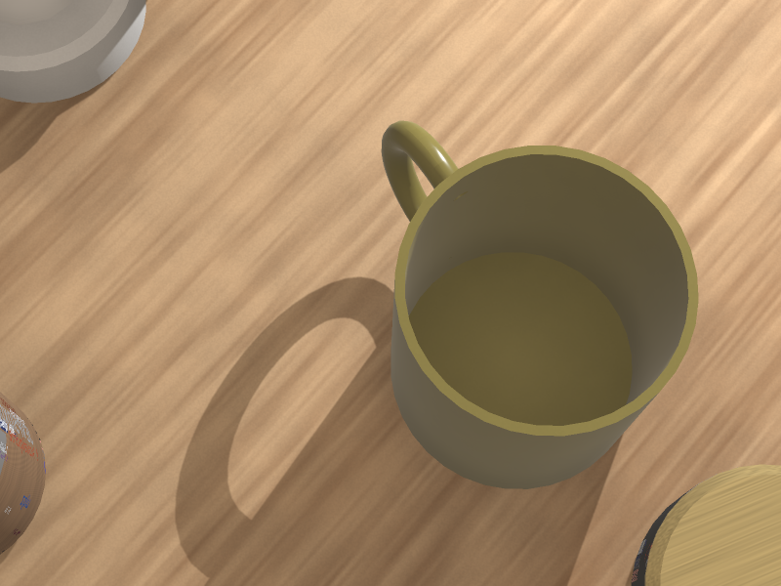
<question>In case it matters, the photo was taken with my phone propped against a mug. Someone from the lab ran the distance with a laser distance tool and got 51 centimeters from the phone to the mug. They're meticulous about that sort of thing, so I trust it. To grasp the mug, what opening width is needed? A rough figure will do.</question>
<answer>9 centimeters</answer>
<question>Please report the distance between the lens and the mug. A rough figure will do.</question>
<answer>51 centimeters</answer>
